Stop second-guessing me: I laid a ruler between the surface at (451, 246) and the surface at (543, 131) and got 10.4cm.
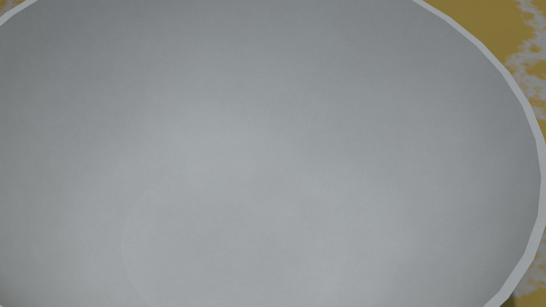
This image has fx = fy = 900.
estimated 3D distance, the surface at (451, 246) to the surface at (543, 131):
10.4cm
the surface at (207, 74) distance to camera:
35.1cm
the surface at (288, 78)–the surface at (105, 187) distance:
8.2cm
